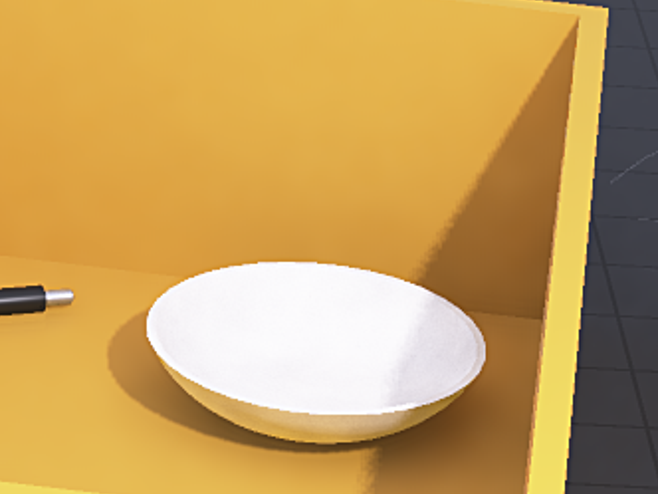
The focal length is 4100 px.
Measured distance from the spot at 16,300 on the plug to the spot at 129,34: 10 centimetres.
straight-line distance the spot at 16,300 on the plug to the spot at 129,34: 10 centimetres
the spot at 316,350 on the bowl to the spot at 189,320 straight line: 5 centimetres
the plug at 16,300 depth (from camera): 142 centimetres
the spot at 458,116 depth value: 142 centimetres
